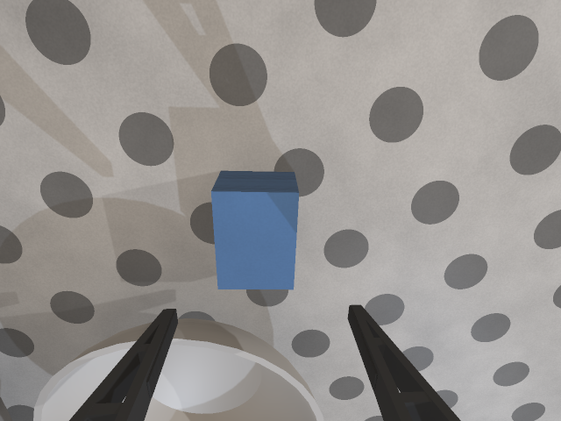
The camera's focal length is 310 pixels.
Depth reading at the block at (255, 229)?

0.11 m.

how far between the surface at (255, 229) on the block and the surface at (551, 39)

0.121 m.

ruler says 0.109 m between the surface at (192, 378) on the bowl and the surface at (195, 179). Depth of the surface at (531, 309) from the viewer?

0.156 m.

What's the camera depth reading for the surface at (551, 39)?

0.105 m.

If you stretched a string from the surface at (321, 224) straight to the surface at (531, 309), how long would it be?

0.118 m.

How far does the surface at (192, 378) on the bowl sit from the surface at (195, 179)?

0.109 m.

